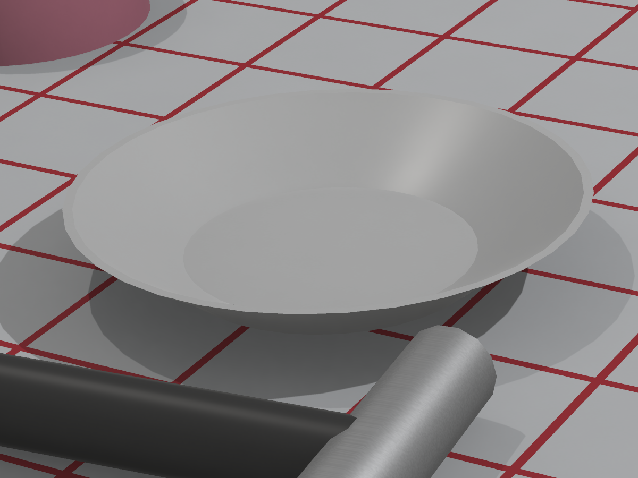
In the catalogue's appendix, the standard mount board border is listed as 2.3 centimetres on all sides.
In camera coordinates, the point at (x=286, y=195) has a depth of 84.9 centimetres.
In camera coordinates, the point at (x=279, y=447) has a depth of 67.3 centimetres.
